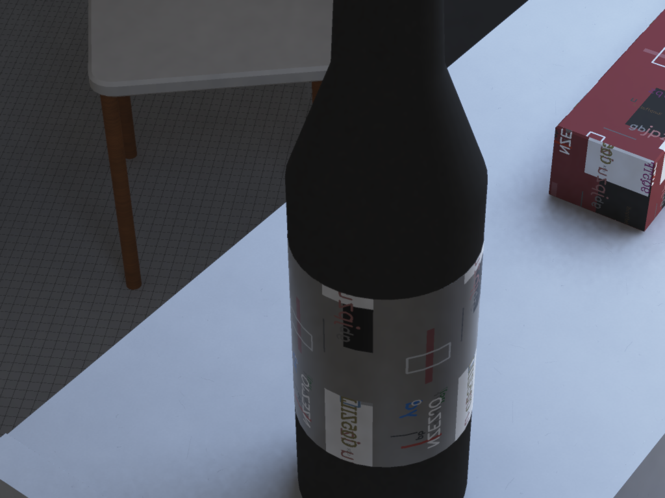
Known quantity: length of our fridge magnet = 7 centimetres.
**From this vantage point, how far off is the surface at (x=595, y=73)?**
73.8 centimetres.

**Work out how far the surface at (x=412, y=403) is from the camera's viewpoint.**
49.2 centimetres.

